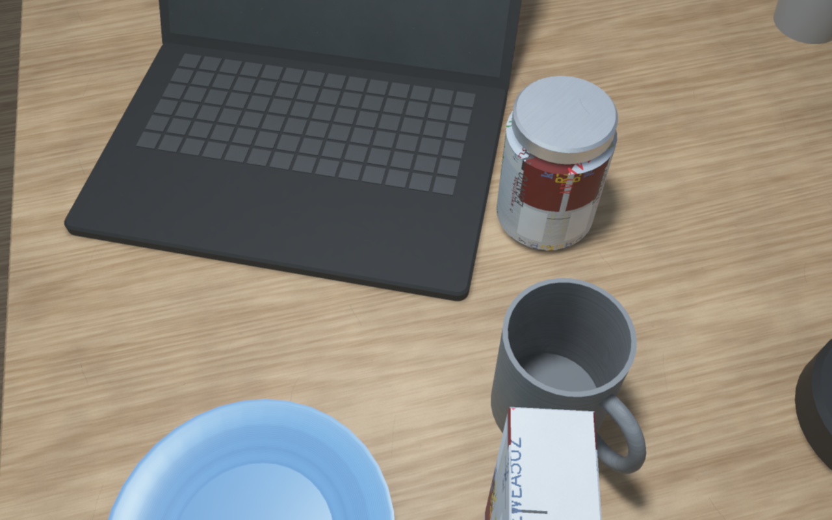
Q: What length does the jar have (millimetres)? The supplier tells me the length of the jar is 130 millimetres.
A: The overall length of the jar works out to 130 millimetres.
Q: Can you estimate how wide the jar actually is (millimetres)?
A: The physical width of the jar comes out to 73 millimetres.
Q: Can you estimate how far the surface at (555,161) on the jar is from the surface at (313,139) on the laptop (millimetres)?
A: The segment joining the surface at (313,139) on the laptop and the surface at (555,161) on the jar has a length of 228 millimetres.
